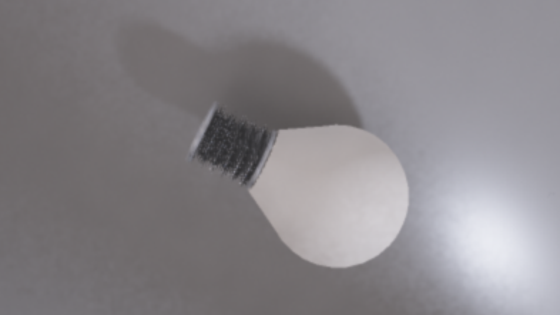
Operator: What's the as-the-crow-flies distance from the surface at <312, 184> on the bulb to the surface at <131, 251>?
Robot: Roughly 11.3 centimetres.
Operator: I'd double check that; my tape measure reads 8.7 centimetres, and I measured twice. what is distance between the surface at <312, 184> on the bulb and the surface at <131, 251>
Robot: I get 8.7 centimetres.
